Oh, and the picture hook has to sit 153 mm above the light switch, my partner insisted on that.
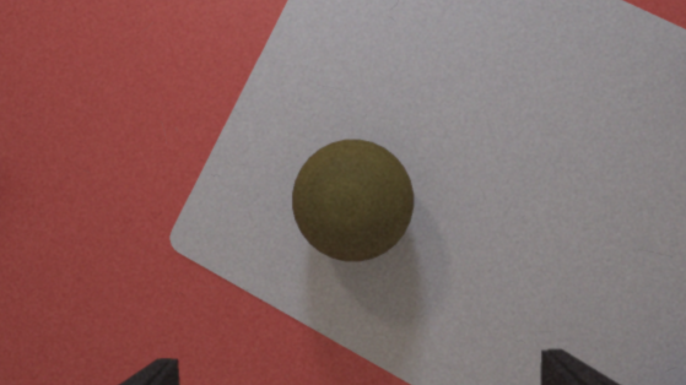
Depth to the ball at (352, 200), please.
243 mm
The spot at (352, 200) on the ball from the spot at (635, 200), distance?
169 mm
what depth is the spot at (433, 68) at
304 mm
